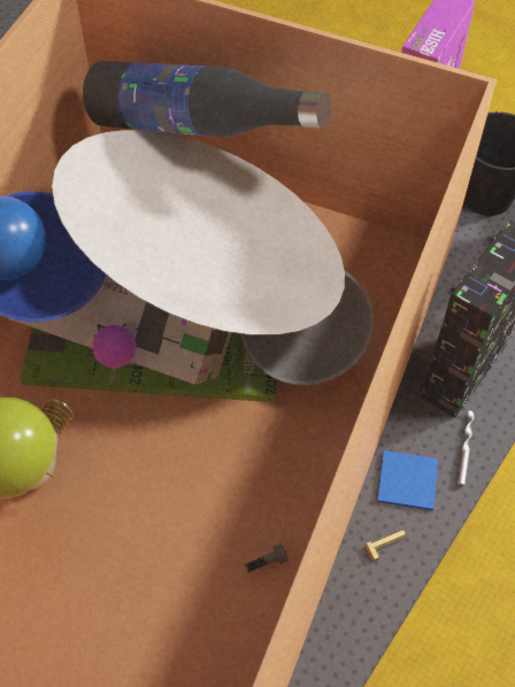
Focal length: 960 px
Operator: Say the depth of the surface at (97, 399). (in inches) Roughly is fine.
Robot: 35
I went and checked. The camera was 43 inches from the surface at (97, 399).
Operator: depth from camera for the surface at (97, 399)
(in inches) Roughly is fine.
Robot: 43
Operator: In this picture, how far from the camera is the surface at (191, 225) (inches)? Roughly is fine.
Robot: 42
